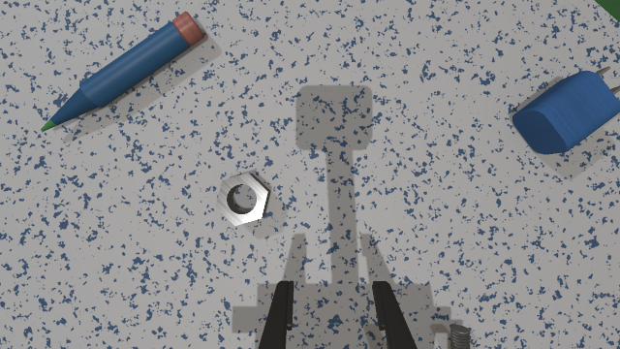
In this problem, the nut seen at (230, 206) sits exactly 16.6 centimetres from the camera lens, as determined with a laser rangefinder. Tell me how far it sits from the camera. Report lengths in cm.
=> 16.6cm
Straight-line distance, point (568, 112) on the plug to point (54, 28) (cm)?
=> about 29cm
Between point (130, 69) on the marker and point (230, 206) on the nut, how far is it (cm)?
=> about 9.2cm
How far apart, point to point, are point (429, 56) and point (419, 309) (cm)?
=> about 14.9cm
